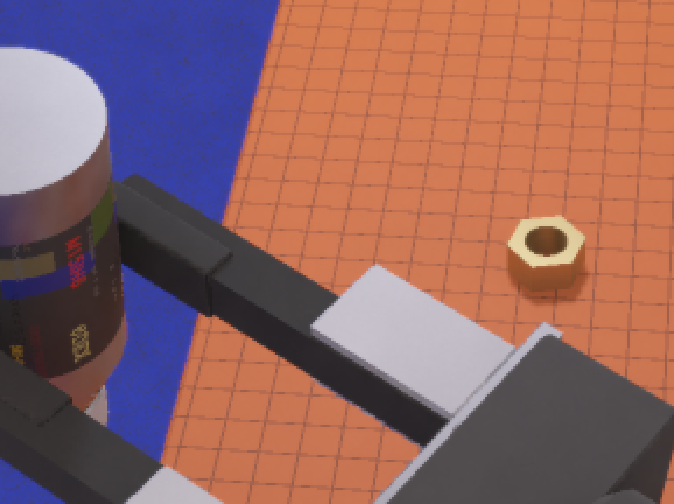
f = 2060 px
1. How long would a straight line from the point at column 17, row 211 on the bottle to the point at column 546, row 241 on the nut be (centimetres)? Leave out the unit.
38.3
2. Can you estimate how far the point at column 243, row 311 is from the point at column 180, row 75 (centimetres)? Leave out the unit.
163.9
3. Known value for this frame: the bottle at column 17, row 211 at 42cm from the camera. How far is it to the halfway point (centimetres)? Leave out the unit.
21
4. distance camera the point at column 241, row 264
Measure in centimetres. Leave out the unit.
46.3
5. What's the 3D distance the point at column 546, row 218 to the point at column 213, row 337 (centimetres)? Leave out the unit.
13.3
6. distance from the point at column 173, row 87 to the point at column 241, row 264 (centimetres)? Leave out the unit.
162.4
